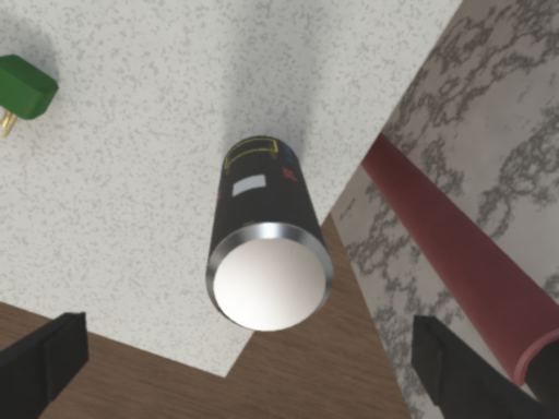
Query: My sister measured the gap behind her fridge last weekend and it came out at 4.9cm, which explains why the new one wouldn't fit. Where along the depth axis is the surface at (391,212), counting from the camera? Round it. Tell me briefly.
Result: In camera coordinates, the surface at (391,212) has a depth of 71cm.
